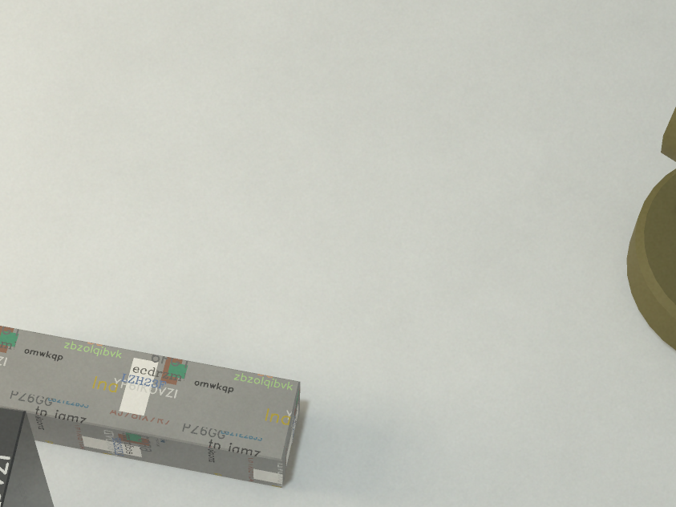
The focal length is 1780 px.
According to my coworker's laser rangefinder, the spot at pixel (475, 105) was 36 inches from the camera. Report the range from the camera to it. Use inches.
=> 36 inches
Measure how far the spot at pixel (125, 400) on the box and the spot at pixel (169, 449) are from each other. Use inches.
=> ~1.2 inches
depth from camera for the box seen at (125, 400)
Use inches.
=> ~31.1 inches
